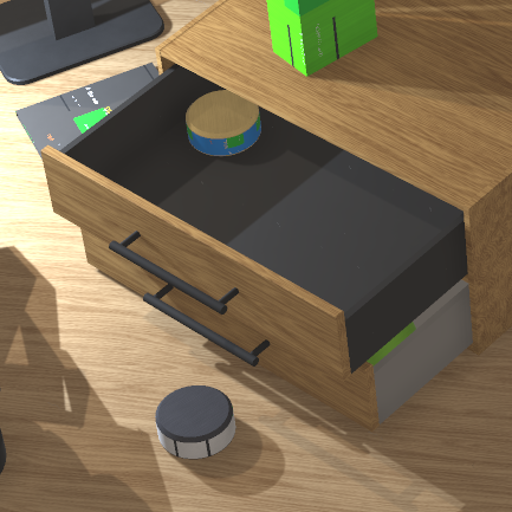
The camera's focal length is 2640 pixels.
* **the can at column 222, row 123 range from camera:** 3.02 m.
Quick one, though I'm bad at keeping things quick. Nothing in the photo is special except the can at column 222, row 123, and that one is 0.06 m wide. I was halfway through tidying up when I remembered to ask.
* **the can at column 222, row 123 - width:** 0.06 m.
